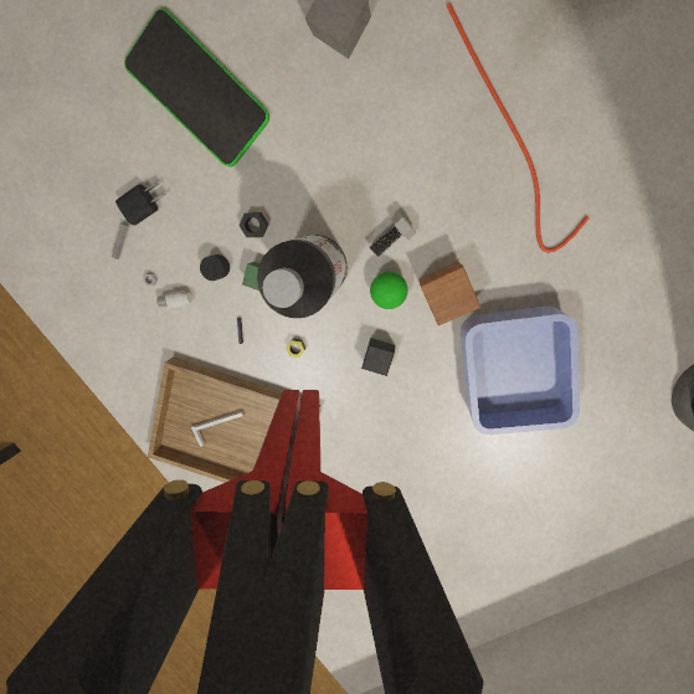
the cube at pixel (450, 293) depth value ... 0.452 meters
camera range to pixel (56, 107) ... 0.49 meters
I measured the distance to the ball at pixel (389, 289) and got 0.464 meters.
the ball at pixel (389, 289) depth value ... 0.464 meters
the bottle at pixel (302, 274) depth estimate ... 0.374 meters
